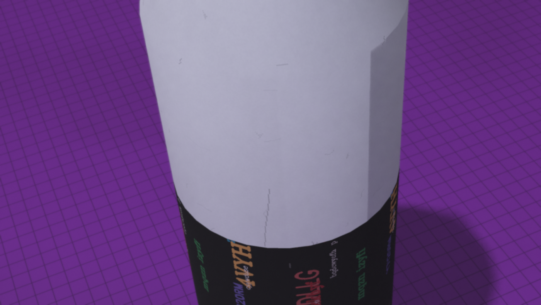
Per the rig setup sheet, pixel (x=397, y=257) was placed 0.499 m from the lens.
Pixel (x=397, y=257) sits 0.499 m from the camera.
